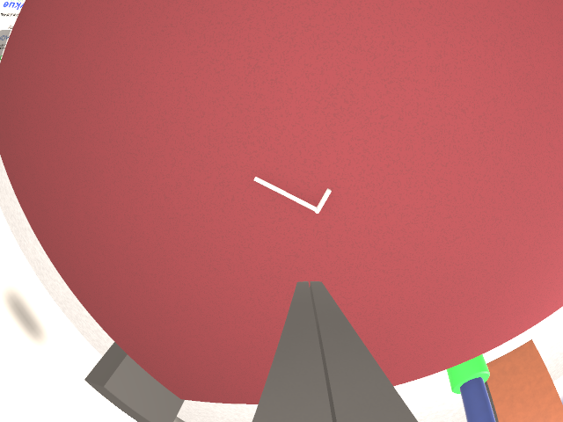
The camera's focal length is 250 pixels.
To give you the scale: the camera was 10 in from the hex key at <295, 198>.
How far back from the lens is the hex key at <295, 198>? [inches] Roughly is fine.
10 in.
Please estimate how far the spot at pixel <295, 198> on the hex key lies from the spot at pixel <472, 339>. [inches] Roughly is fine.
15 in.
